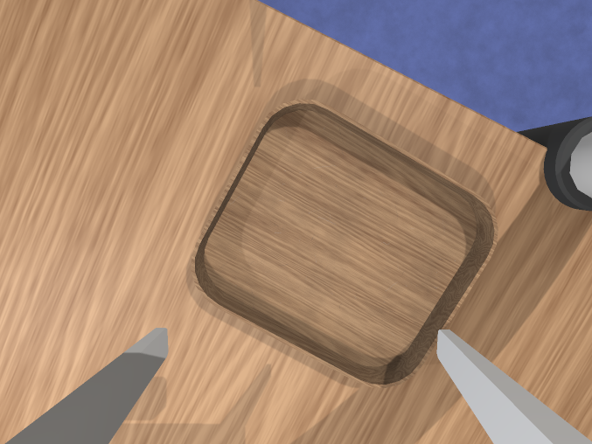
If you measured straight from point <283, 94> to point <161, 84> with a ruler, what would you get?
about 11.5 centimetres
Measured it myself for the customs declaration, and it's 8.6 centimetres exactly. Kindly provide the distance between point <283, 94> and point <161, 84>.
8.6 centimetres
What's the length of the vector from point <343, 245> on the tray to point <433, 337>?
about 9 centimetres
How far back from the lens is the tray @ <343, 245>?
about 28.2 centimetres
